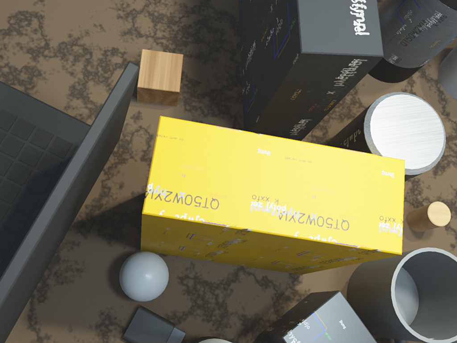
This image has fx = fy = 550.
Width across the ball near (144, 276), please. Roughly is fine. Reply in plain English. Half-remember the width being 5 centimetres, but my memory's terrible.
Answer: It's about 4 centimetres across.
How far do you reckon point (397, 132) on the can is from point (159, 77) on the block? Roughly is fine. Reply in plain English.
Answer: approx 22 centimetres
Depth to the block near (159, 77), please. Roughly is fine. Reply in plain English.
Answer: About 51 centimetres.
